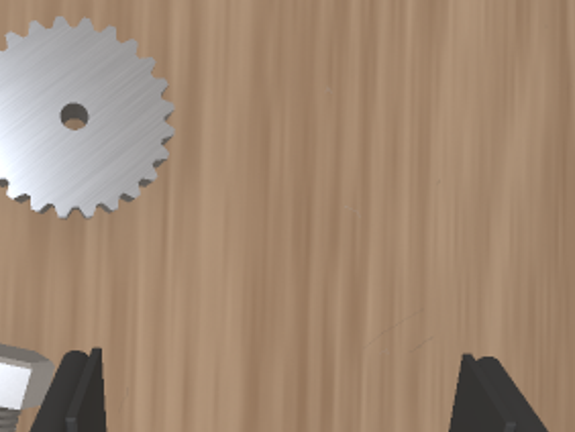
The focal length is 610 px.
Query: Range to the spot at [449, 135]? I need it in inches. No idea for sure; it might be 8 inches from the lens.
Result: around 8.2 inches
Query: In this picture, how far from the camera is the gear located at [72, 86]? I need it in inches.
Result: around 5.8 inches
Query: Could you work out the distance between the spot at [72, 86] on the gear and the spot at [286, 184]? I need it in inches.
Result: around 2.7 inches
